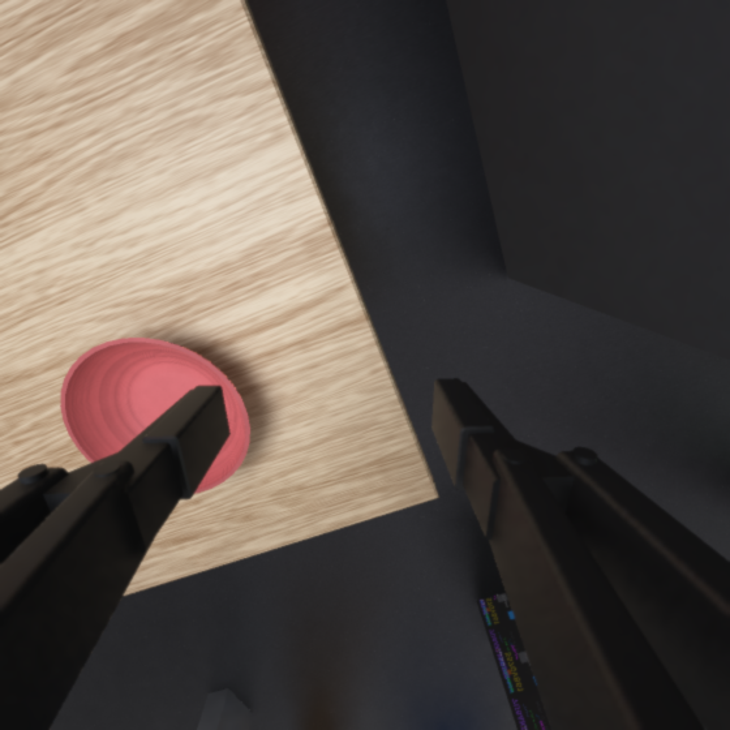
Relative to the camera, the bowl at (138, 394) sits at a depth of 268 millimetres.
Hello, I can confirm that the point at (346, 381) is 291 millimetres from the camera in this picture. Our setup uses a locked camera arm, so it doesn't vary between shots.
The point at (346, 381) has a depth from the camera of 291 millimetres.
